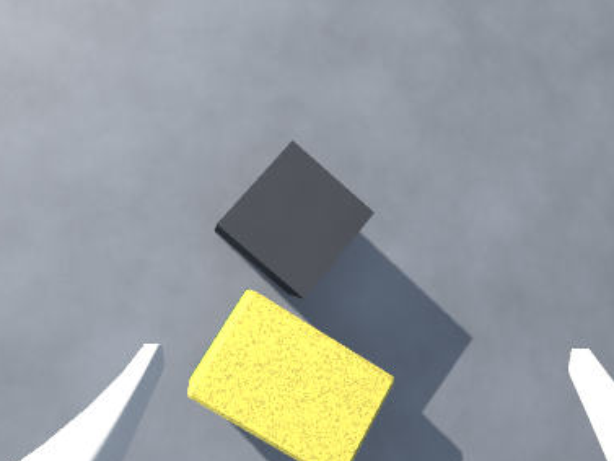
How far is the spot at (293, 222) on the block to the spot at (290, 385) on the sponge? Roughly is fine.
About 8 centimetres

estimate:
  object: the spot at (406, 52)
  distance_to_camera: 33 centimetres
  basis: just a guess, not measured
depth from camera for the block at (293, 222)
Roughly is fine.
About 29 centimetres

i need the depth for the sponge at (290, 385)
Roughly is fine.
About 30 centimetres

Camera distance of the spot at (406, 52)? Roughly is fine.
About 36 centimetres

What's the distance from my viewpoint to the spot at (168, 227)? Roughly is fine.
About 33 centimetres

